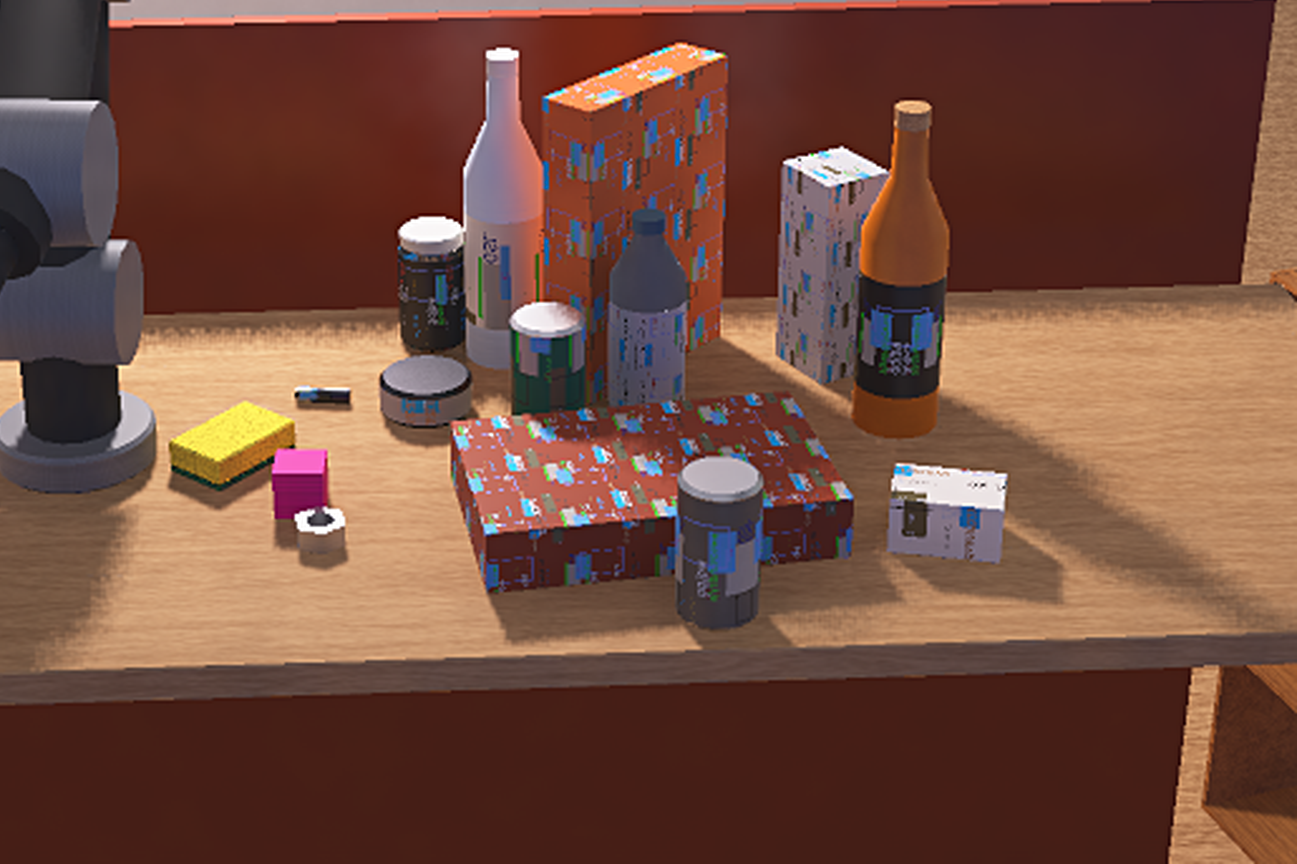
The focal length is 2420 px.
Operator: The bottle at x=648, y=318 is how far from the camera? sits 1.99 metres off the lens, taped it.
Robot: 1.99 metres
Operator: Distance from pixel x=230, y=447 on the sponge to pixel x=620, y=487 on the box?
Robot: approximately 0.33 metres
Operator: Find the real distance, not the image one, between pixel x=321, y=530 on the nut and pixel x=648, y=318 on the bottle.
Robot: approximately 0.33 metres
